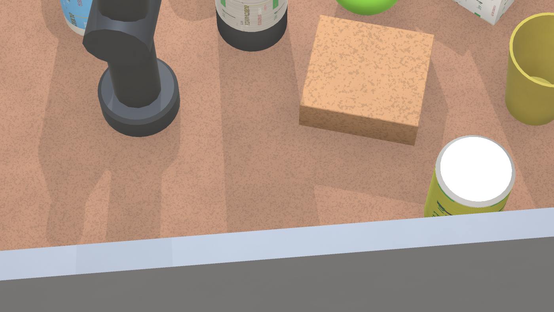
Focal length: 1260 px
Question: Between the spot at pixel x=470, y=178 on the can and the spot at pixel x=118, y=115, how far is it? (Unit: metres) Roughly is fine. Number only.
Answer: 0.36

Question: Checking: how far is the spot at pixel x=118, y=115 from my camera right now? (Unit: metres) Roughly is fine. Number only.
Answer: 1.28

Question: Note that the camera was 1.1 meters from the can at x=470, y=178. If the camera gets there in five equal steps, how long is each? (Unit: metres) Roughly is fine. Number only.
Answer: 0.22

